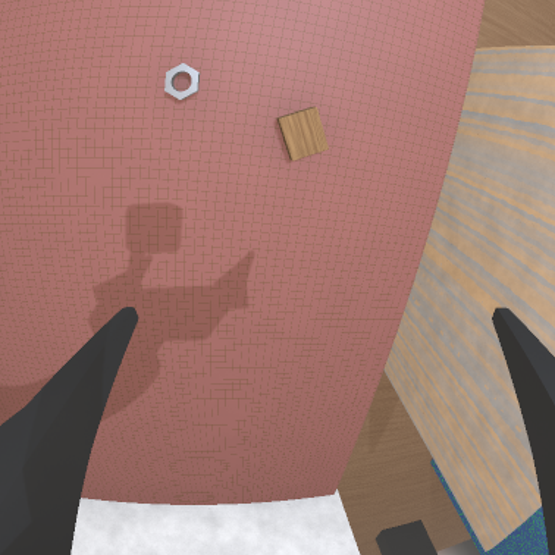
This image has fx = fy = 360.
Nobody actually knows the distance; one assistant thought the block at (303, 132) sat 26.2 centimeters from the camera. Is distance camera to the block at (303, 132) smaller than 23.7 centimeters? no
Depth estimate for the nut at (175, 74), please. 29.9 centimeters
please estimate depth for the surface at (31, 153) 32.1 centimeters
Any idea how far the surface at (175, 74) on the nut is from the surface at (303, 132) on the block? 14.1 centimeters
